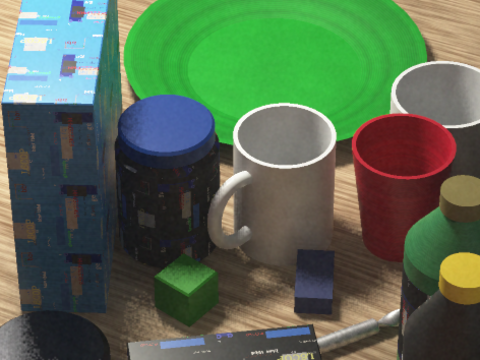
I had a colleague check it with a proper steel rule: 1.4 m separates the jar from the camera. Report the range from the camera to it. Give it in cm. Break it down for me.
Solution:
Depth = 140.0 cm (your figure)
No estimate is needed, so the answer is 140.0 cm.
